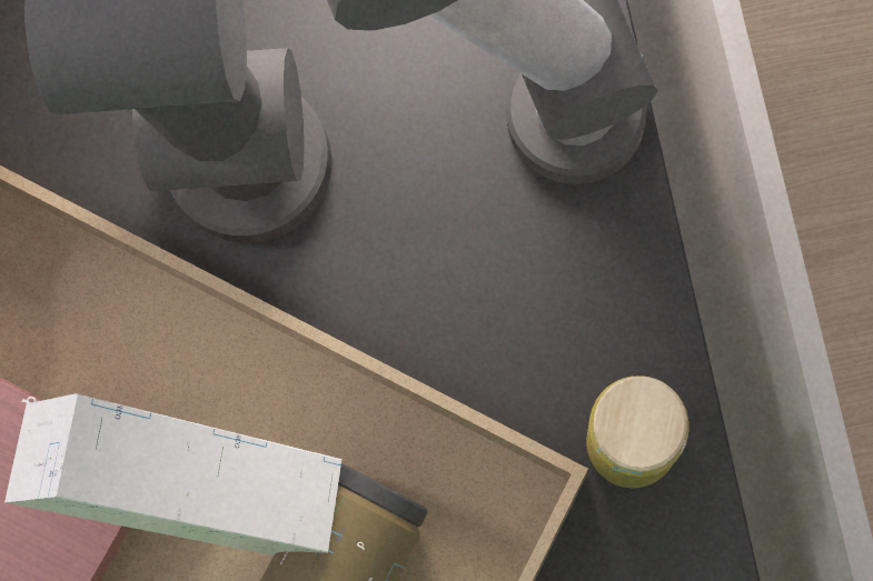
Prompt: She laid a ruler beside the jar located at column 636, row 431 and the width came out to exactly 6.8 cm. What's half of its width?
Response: 3.4 cm

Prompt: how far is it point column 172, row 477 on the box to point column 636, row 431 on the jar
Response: 31.5 cm

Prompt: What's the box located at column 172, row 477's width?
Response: 7.8 cm

